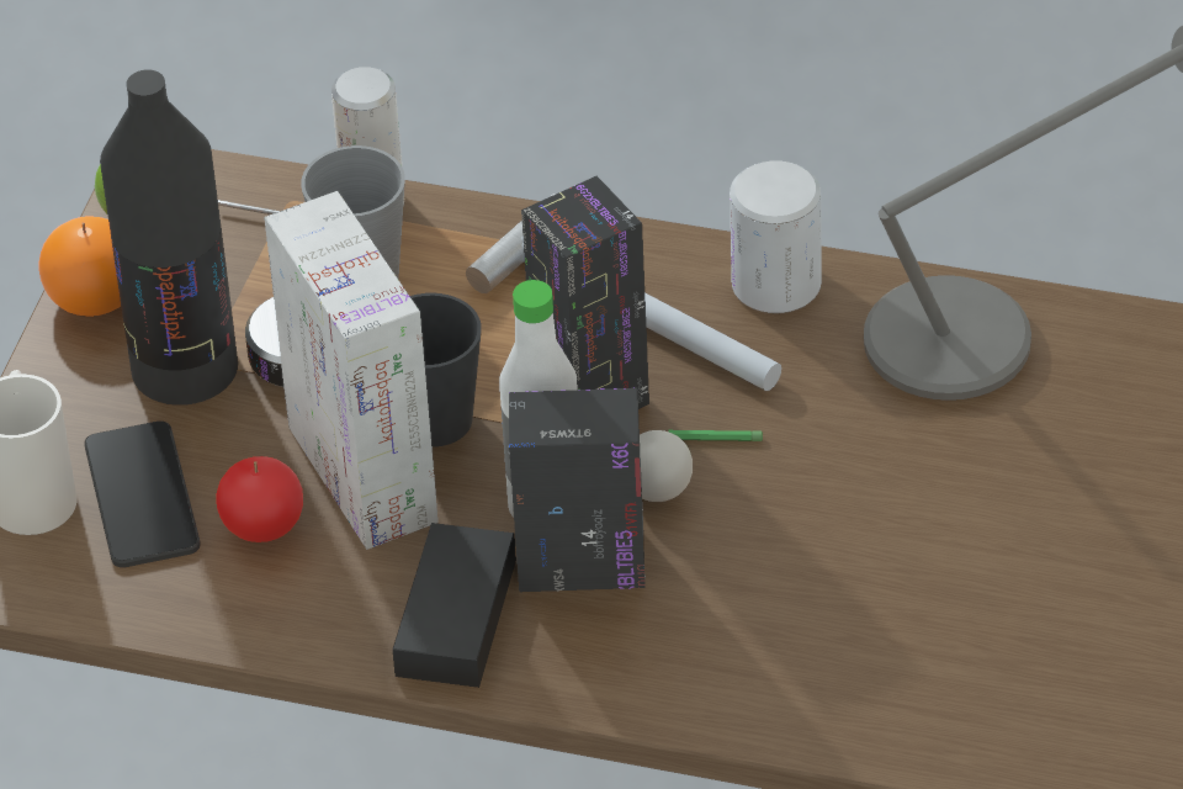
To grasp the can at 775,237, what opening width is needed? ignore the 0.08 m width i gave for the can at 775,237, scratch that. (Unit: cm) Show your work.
Depth: about 389.2 cm
Edges: (731, 237), (820, 236)
Size in the image = sqrt((820 - 731)^2 + (237 - 236)^2) = 89 px
Focal length: about 4780 px
Actual size = depth * size in the image / focal length = 389.2 * 89 / 4780 = 7.2 cm
